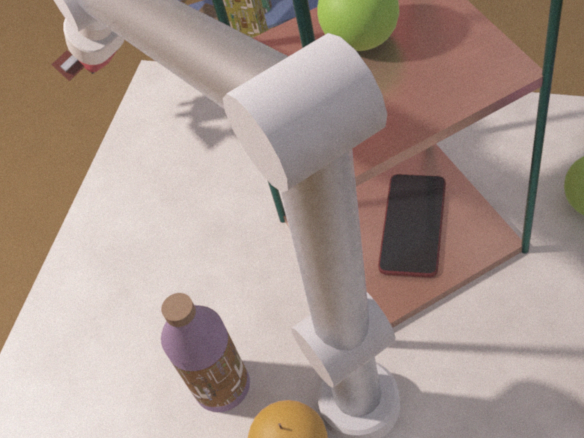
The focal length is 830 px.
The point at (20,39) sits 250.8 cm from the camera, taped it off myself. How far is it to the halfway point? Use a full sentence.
That would be 125.4 cm.
